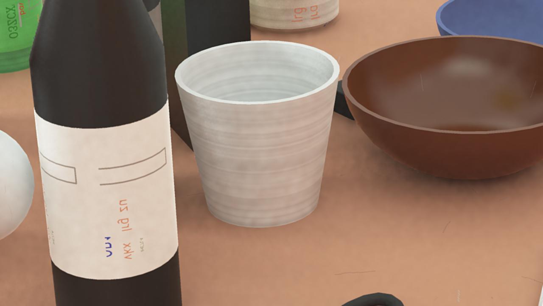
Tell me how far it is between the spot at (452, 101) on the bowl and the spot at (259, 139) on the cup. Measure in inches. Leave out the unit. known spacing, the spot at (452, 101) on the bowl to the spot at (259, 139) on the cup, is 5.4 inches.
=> 5.4
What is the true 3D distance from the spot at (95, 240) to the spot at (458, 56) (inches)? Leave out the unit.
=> 9.6
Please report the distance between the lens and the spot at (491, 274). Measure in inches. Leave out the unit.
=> 22.7
